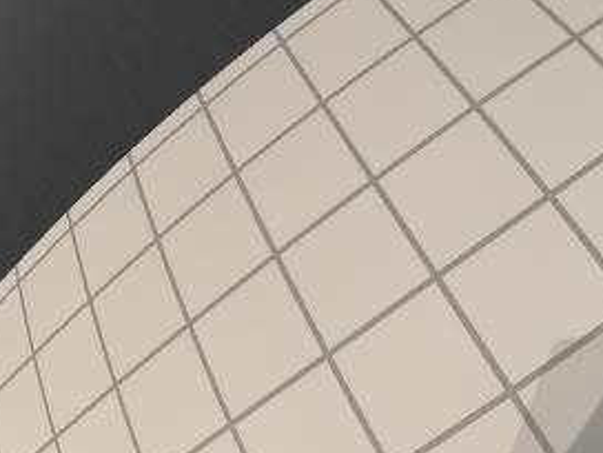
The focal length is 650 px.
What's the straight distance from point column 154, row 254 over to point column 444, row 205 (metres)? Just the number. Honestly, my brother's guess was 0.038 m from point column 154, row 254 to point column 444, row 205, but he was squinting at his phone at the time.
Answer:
0.088
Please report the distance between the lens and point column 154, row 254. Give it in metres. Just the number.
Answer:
0.188
